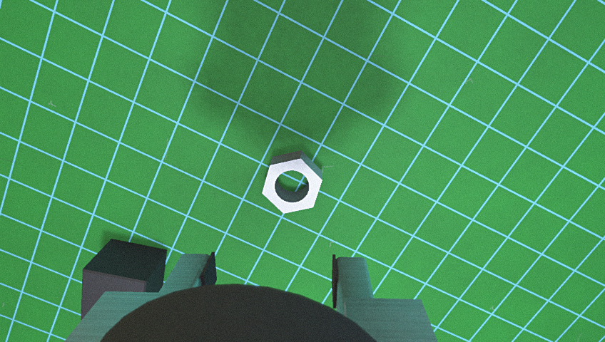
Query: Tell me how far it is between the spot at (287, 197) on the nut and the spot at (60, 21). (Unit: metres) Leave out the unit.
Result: 0.163
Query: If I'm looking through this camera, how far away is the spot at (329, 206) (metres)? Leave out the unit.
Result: 0.258
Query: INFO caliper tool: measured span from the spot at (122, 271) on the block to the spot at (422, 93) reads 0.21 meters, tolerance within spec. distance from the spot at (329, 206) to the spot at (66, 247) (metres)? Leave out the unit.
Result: 0.184
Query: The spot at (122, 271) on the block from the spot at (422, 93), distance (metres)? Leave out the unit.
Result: 0.21
